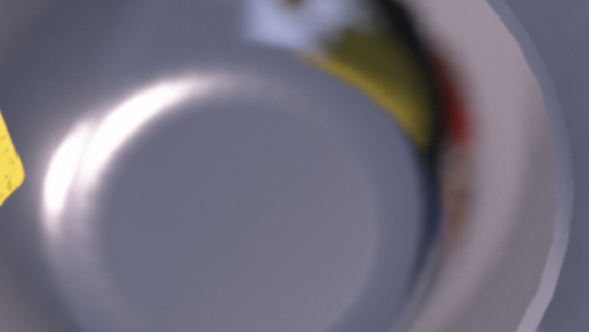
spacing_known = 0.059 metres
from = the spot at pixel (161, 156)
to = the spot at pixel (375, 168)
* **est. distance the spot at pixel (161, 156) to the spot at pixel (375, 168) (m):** 0.059
